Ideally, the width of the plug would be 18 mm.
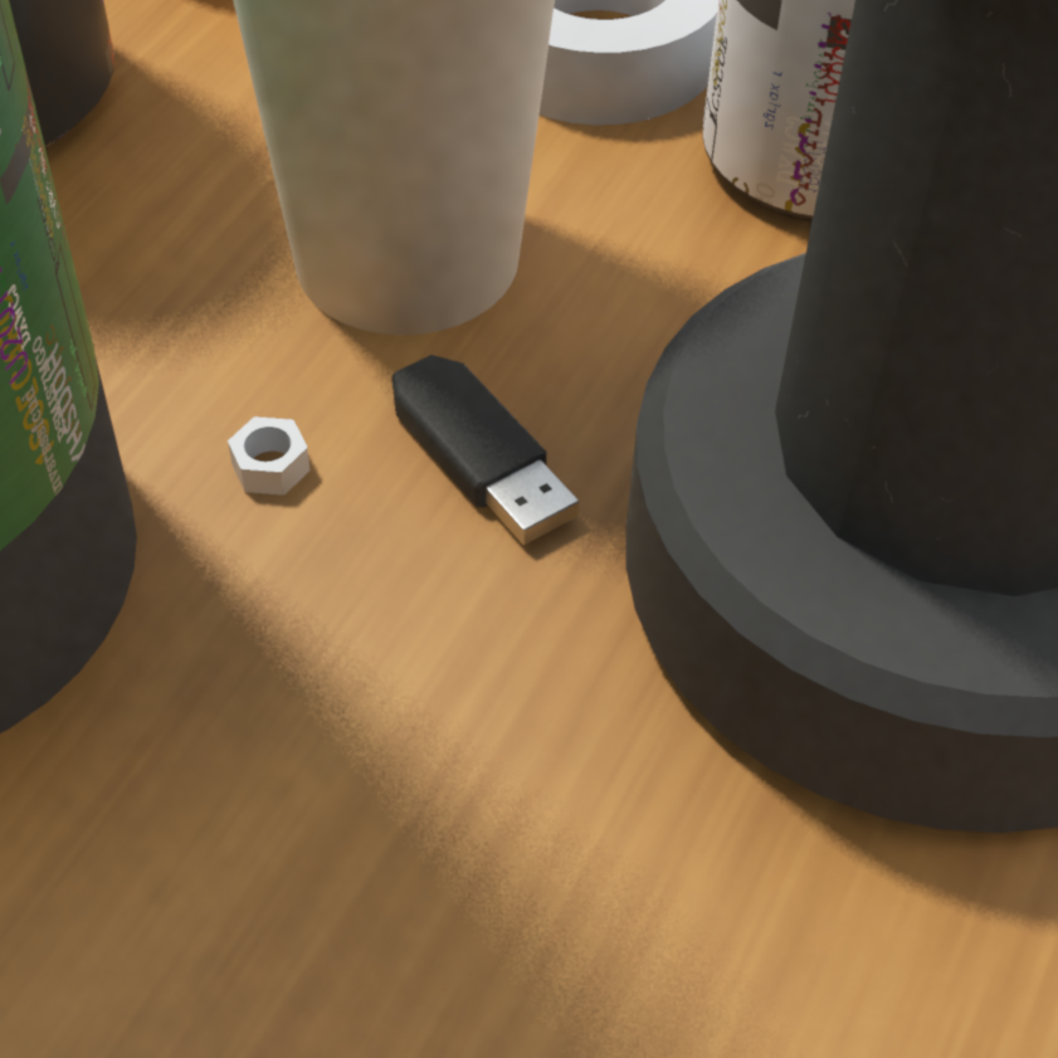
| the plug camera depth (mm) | 307 |
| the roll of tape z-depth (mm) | 361 |
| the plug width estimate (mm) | 17 |
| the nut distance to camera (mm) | 316 |
